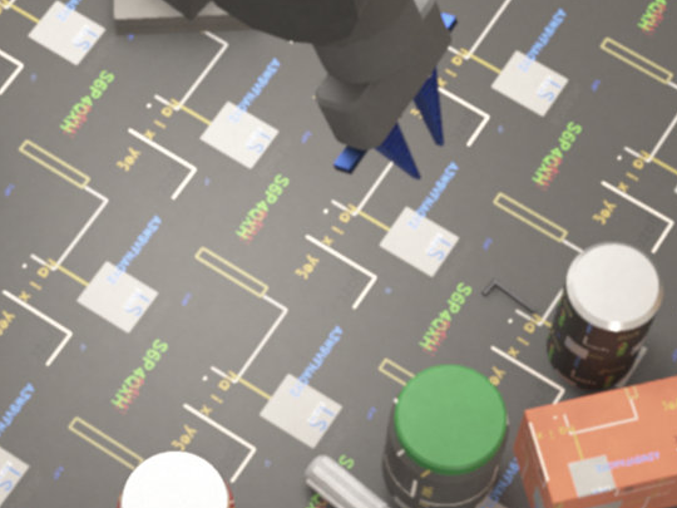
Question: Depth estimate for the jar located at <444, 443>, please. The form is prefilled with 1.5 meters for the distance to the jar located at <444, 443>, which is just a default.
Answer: approximately 1.44 meters

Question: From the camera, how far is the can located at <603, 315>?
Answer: approximately 1.47 meters

